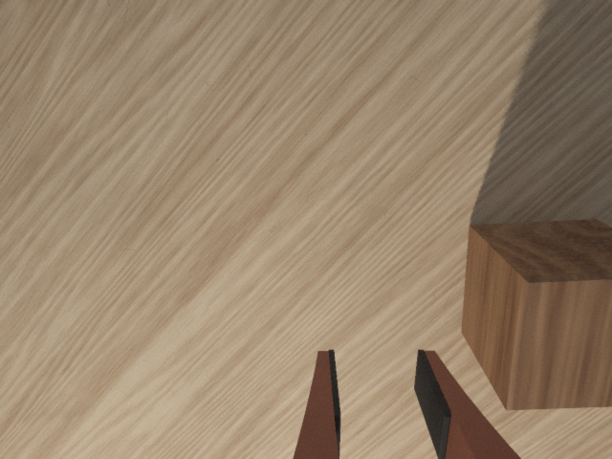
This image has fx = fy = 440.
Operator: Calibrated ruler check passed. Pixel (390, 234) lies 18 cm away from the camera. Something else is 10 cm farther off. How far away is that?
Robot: Going by the figure you gave, it's 28 cm.
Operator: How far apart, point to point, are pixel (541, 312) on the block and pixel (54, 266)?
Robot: It comes to 19 cm.
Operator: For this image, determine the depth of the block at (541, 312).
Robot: 13 cm from the camera.
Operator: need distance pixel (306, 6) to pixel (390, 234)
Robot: Straight line: 9 cm.
